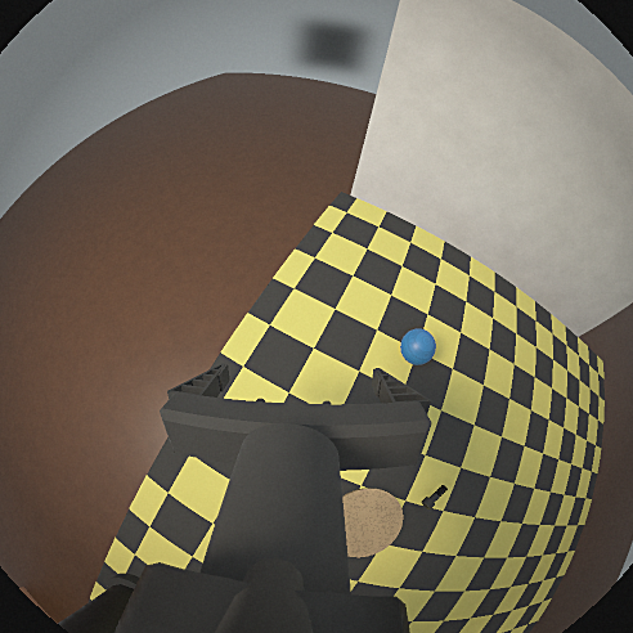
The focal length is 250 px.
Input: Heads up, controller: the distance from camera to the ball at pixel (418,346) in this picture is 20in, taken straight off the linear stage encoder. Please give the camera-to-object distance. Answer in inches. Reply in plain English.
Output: Depth: 20in.
